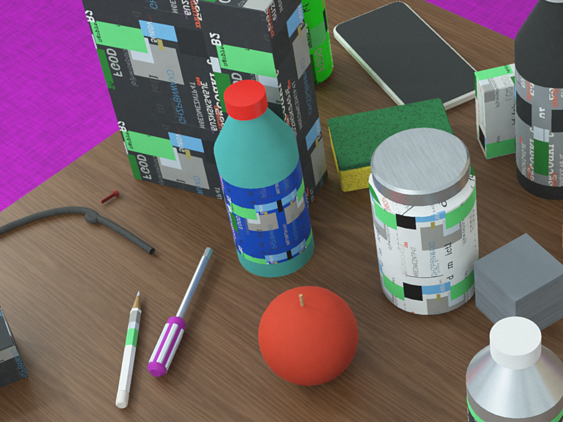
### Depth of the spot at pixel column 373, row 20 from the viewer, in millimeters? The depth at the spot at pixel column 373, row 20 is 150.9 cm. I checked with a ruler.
1509

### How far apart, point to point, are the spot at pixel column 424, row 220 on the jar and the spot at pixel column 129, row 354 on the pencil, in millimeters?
307

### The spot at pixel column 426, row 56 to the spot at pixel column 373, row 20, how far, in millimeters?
97

